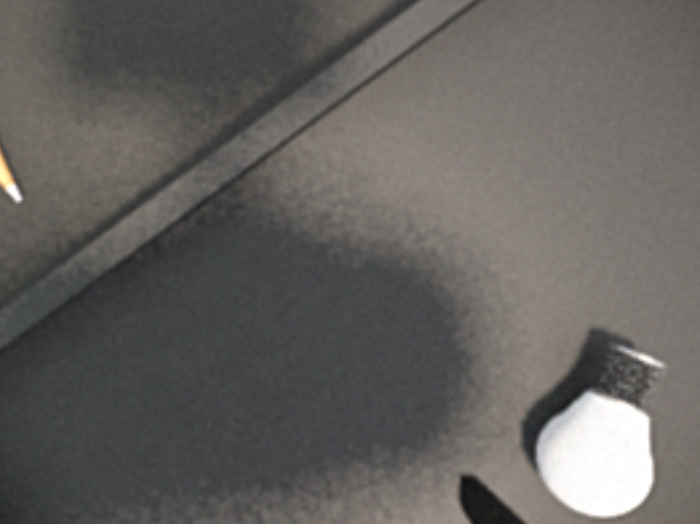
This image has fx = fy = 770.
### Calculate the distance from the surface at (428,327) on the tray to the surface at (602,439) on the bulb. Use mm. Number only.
42

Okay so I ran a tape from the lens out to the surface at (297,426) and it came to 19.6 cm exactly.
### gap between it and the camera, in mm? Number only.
196

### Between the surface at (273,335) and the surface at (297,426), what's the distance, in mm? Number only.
23

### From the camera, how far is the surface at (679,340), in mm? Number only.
208

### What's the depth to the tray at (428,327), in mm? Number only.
200

